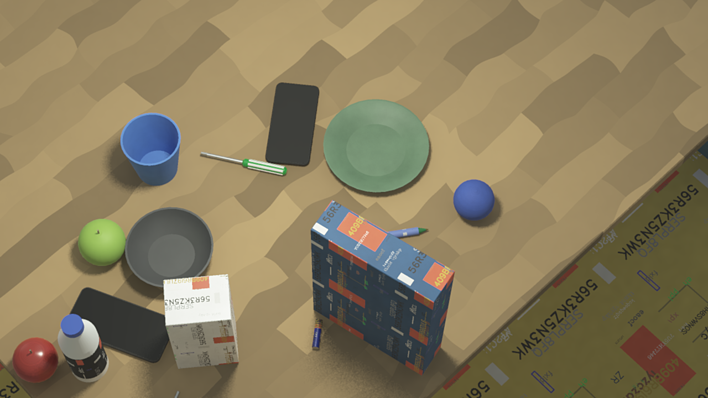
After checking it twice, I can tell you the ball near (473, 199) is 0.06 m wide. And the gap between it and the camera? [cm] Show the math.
Actual size = 6.0 cm (as stated)
Edge pixels: (453, 200), (494, 200)
Size in pixels = 494 − 453 = 41 px
Focal length ≈ 1440 px
Depth = focal length × actual size / size in pixels = 1440 × 6.0 / 41 = 210.7 cm
